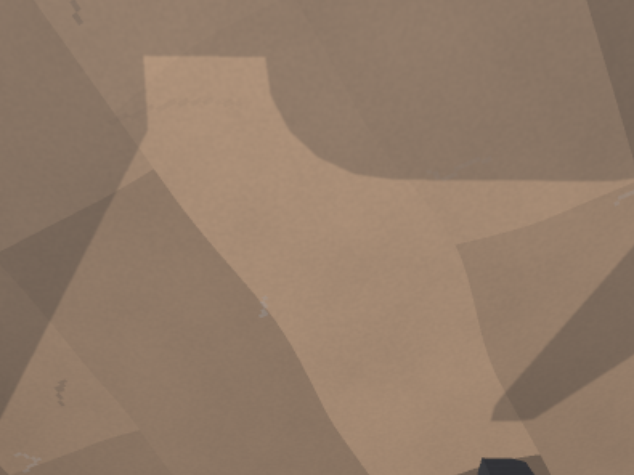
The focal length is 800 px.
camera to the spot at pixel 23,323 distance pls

123 mm

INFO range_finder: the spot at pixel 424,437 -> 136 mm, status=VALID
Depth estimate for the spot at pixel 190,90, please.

97 mm

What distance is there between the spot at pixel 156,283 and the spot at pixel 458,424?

57 mm

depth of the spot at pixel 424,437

136 mm

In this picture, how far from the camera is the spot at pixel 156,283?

113 mm

